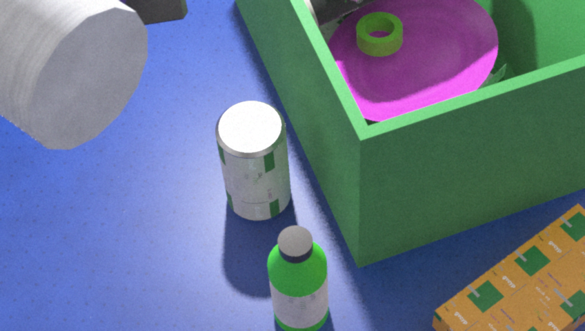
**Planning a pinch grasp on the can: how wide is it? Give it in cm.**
6.4 centimeters wide.

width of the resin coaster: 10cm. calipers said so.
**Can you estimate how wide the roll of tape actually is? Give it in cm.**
Somewhere near 4.7 centimeters.

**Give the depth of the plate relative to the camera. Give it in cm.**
I'd say 109.1 centimeters.

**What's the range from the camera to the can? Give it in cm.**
Somewhere near 95.9 centimeters.

